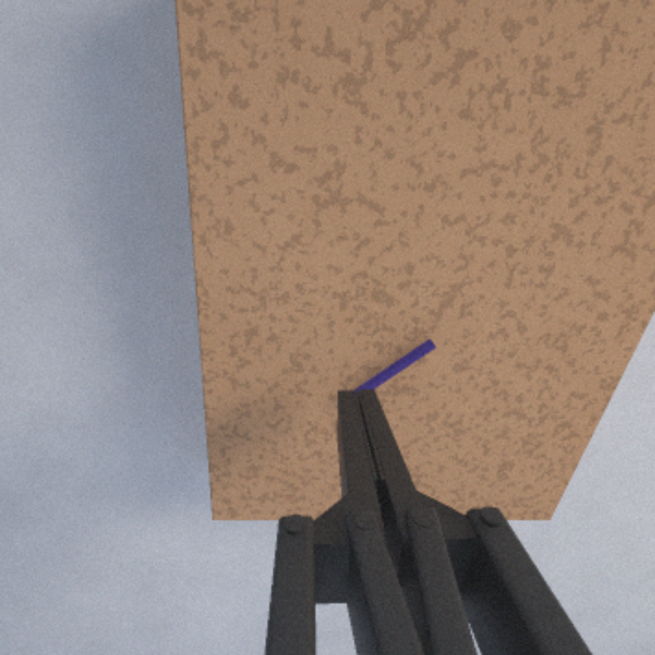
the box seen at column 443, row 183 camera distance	134 mm.
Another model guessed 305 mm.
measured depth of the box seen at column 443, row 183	134 mm.
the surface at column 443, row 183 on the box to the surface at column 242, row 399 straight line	110 mm.
